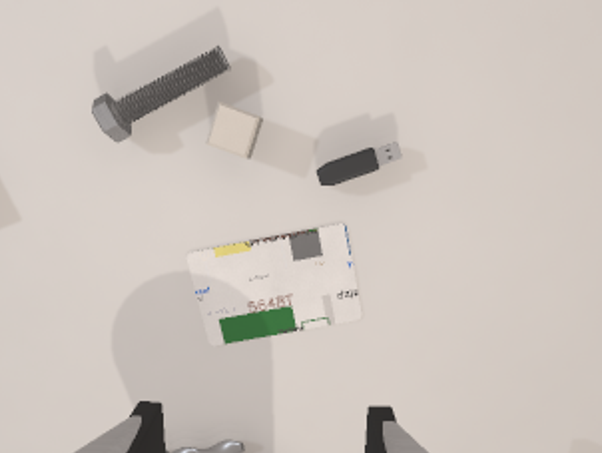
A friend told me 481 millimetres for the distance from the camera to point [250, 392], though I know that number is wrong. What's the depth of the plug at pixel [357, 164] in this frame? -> Somewhere near 234 millimetres.
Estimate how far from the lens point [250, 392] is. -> Depth: 266 millimetres.
